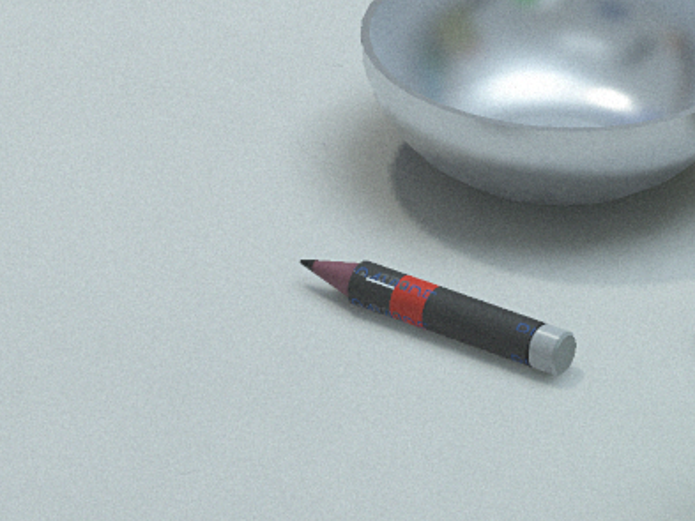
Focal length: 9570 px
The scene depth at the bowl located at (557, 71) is 3.2 m.
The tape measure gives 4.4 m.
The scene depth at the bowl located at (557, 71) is 4.4 m.
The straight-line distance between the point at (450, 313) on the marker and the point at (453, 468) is 0.1 m.
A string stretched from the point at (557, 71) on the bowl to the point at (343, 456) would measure 0.3 m.
